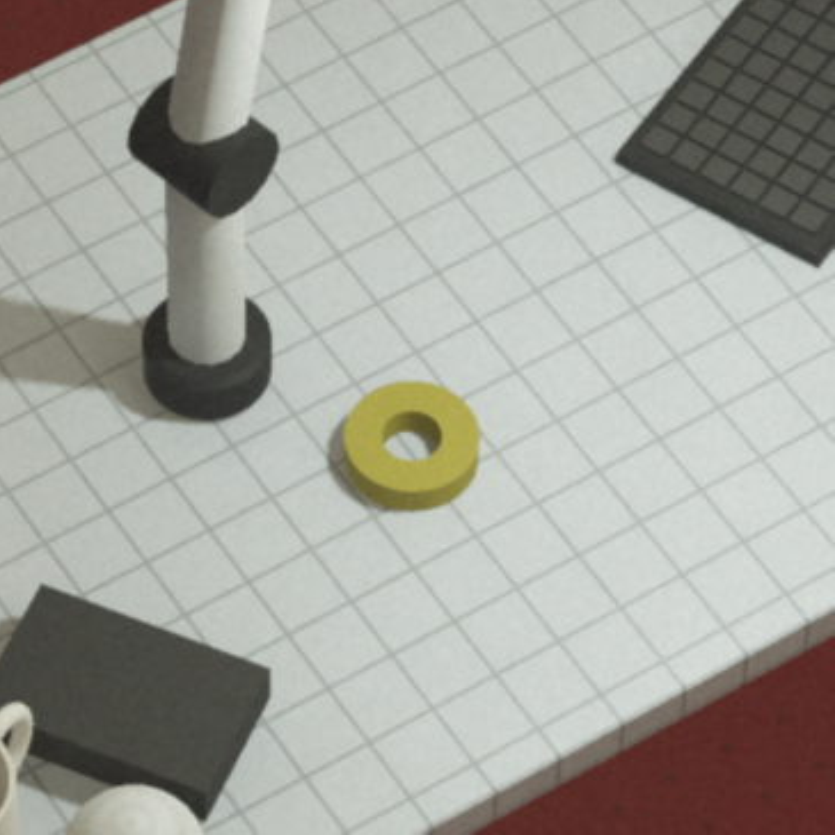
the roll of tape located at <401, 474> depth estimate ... 282cm.
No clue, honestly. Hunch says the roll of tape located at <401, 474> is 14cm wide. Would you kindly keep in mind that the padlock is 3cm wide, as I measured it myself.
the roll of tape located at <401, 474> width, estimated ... 7cm.
